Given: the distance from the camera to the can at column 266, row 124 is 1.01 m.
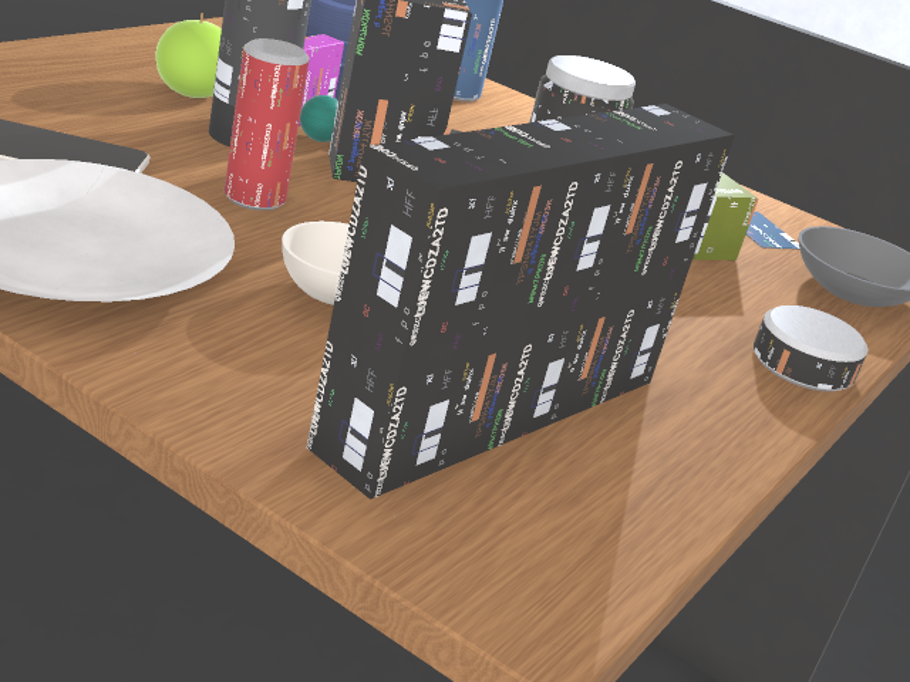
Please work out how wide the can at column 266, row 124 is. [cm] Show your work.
Depth ≈ 101.0 cm (your figure)
Opposite edges: (233, 119), (296, 130)
Size in the image = √((296 - 233)² + (130 - 119)²) = 64 px
Focal length ≈ 1230 px
Real size = depth × size in the image / focal length = 101.0 × 64 / 1230 = 5.3 cm
